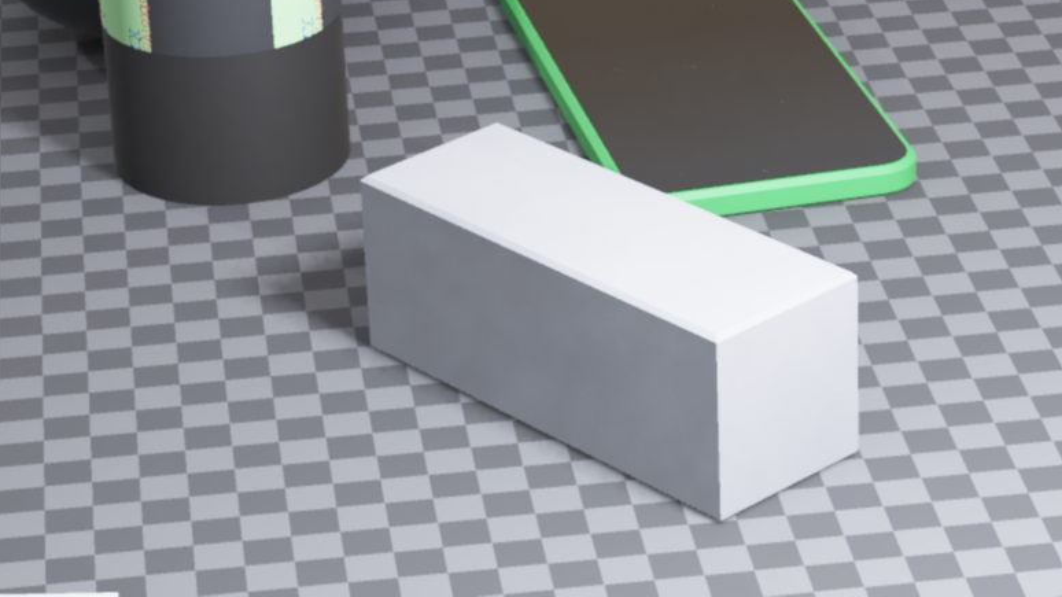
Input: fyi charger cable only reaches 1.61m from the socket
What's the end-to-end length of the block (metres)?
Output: 0.12m.
